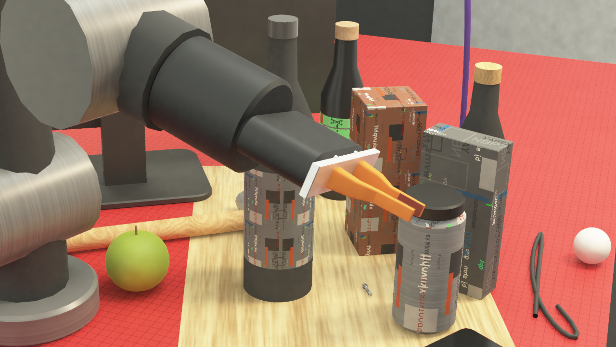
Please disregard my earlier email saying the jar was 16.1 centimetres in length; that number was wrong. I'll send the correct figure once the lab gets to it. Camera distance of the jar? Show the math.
Real size ≈ 15.3 cm
Opposite edges: (420, 333), (435, 183)
Size in pixels = √((435 - 420)² + (333 - 183)²) = 151 px
Focal length ≈ 980 px
Distance from the camera = focal length · real size / size in pixels = 980 · 15.3 / 151 = 99.3 cm
